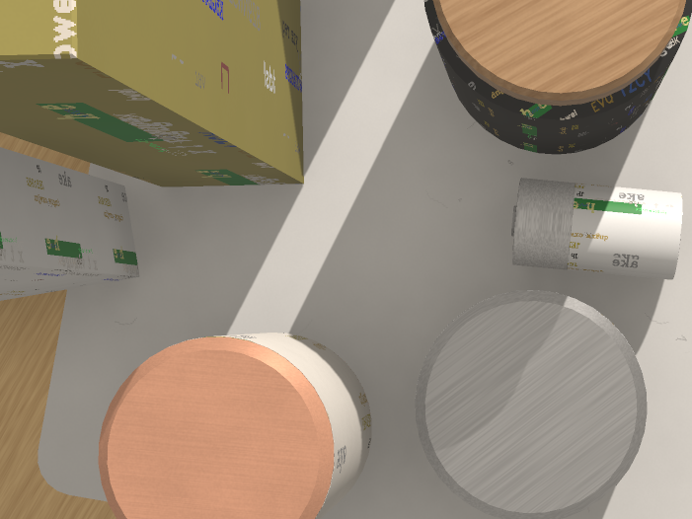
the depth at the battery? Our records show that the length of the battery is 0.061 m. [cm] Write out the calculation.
Actual size = 6.1 cm (from the question)
Edge pixels: (513, 220), (680, 236)
Size in the image = √((680 − 513)² + (236 − 220)²) = 168 px
Focal length ≈ 1440 px
Distance from the camera = focal length × actual size / size in the image = 1440 × 6.1 / 168 = 52.3 cm
